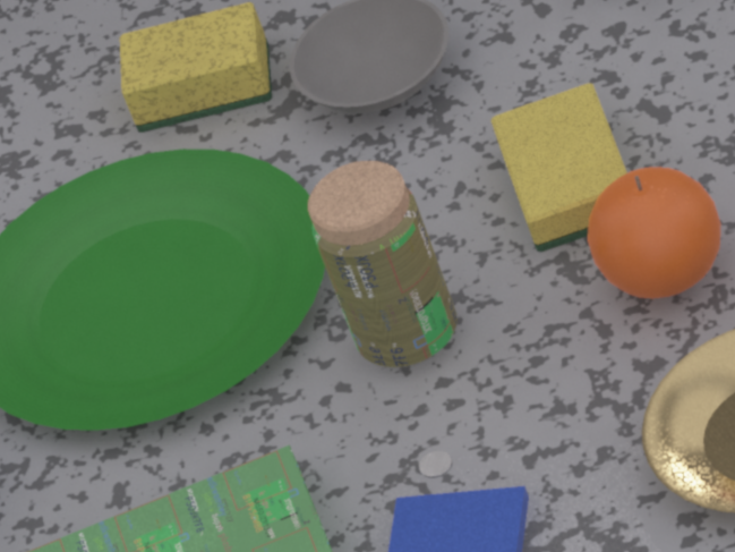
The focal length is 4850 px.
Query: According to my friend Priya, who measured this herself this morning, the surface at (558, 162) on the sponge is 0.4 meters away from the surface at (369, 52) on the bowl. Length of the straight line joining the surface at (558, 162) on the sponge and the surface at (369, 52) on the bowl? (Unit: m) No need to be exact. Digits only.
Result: 0.4
